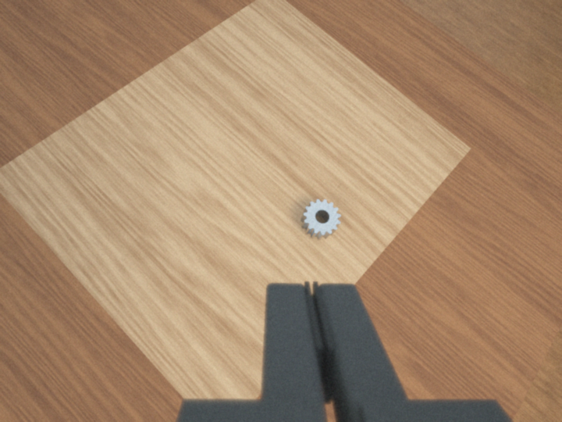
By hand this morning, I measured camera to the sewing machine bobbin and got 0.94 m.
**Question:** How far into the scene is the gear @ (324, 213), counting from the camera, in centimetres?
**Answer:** 28.3 centimeters.

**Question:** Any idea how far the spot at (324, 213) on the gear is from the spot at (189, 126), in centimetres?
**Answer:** 13.5 centimeters.

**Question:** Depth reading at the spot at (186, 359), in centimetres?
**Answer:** 24.4 centimeters.

